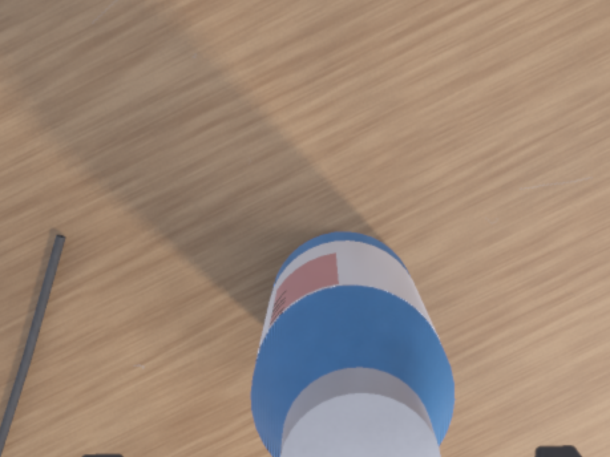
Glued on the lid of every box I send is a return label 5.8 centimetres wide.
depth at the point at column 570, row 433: 26.6 centimetres
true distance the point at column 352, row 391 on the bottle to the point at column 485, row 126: 12.7 centimetres
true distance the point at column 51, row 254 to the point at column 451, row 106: 13.4 centimetres
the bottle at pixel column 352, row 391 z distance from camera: 14.7 centimetres
